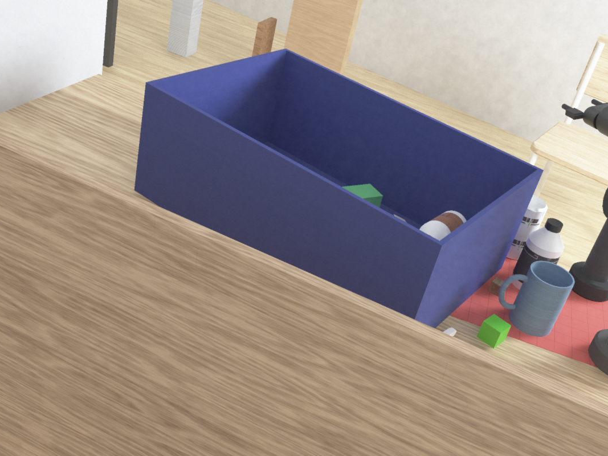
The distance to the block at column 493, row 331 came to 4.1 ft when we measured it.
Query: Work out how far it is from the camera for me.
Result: 4.1 ft
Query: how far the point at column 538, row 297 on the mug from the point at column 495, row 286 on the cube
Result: about 0.4 ft
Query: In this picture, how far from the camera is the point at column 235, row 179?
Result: about 4.1 ft
